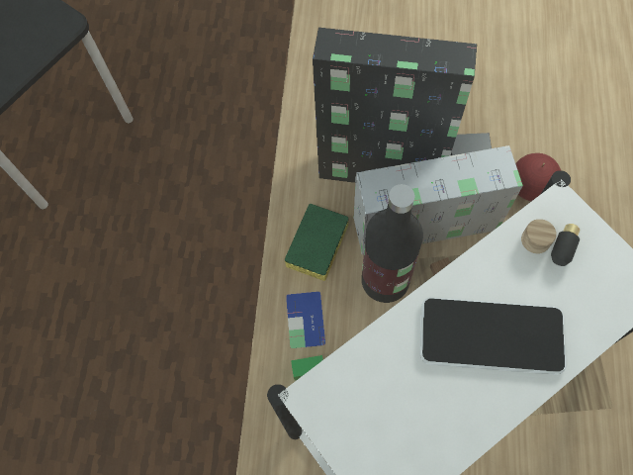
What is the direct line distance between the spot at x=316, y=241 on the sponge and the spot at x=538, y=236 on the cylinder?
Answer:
approx. 0.411 meters
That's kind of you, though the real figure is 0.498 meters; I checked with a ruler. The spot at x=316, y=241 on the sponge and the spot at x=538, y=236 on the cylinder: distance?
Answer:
0.498 meters
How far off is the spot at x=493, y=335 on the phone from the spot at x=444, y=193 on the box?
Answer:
approx. 0.356 meters
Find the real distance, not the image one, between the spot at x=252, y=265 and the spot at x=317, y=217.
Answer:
approx. 1.152 meters
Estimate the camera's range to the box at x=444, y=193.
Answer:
approx. 1.167 meters
